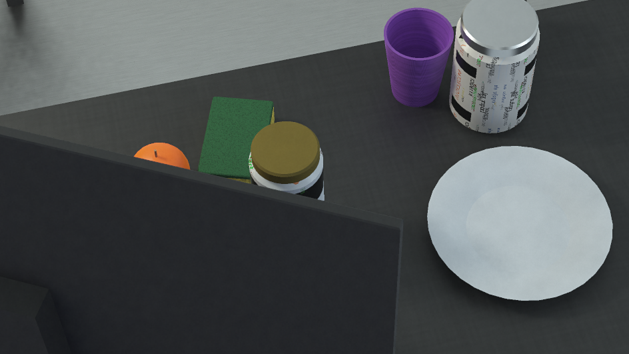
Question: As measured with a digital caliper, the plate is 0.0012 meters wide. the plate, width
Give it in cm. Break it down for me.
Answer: 0.0012 meters can't be right, so I'll go by the picture.
Distance from the camera ≈ 129.0 cm
Edge pixels: (428, 223), (612, 223)
Size in pixels = 612 − 428 = 184 px
Focal length ≈ 1310 px
Real size = distance from the camera × size in pixels ÷ focal length = 129.0 × 184 ÷ 1310 = 18.1 cm
